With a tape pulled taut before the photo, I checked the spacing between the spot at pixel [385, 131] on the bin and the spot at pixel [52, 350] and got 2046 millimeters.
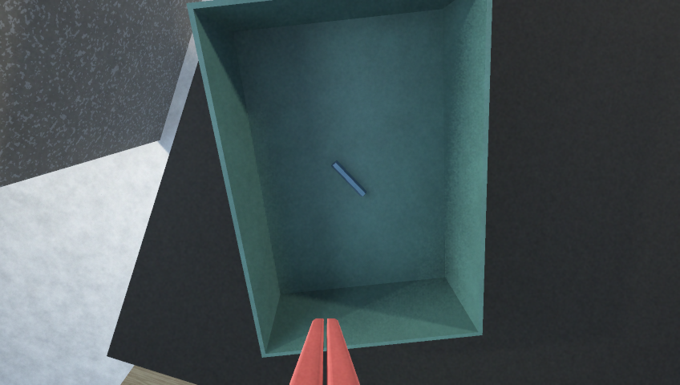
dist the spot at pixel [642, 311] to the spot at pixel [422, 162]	375 millimeters
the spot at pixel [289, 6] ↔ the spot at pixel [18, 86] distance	672 millimeters
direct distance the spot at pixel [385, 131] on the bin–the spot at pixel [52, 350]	2046 millimeters
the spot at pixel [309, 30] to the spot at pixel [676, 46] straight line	383 millimeters
